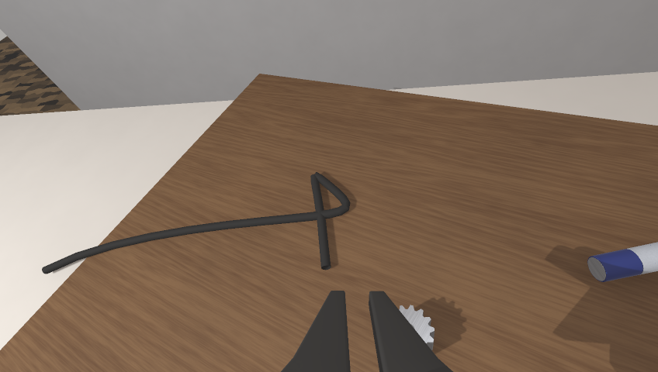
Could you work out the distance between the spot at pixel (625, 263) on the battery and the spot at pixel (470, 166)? ~0.107 m
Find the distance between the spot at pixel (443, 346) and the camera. ~0.183 m
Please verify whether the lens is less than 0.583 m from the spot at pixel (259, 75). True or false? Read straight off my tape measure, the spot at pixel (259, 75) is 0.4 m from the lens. True
